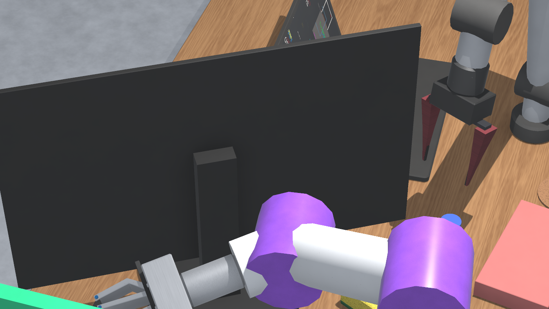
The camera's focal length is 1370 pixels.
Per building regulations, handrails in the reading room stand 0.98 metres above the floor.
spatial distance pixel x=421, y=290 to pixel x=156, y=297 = 0.38 metres
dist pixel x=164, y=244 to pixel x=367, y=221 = 0.31 metres
